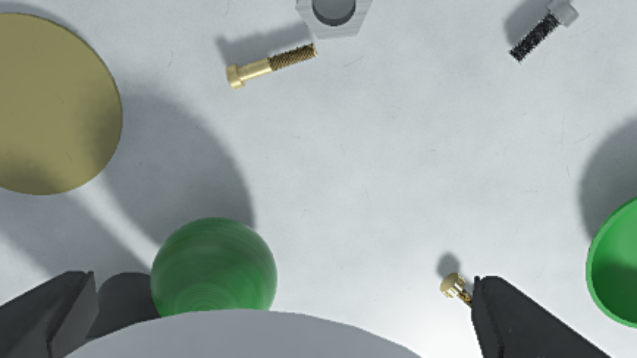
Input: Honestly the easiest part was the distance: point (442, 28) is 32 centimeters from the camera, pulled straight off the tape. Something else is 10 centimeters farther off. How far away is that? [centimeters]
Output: 42
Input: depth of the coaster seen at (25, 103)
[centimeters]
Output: 33
